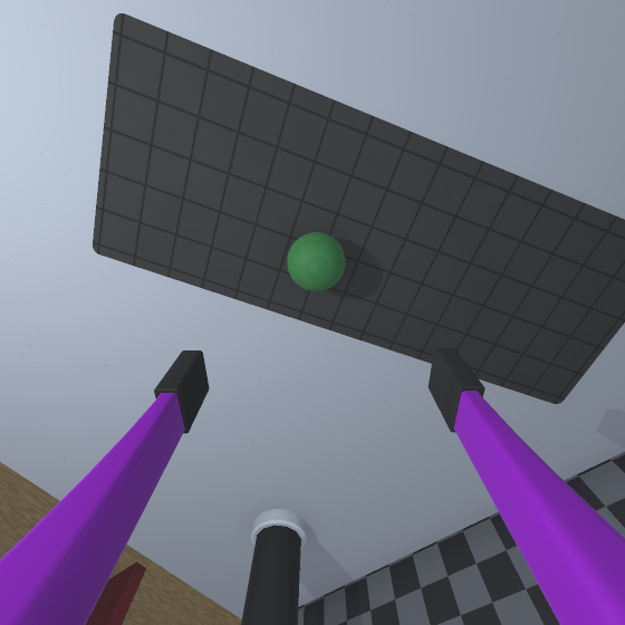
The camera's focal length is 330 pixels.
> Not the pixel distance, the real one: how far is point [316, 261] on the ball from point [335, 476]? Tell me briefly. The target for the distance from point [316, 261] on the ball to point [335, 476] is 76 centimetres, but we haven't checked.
Approximately 35.2 centimetres.
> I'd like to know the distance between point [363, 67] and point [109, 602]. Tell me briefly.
Roughly 275.7 centimetres.
